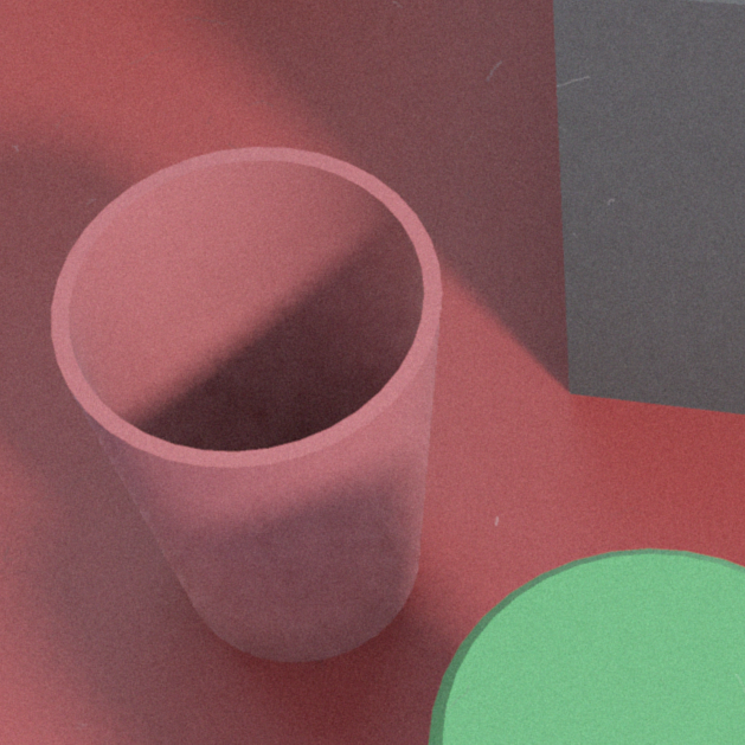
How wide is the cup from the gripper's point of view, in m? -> 0.062
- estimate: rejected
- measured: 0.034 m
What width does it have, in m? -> 0.034
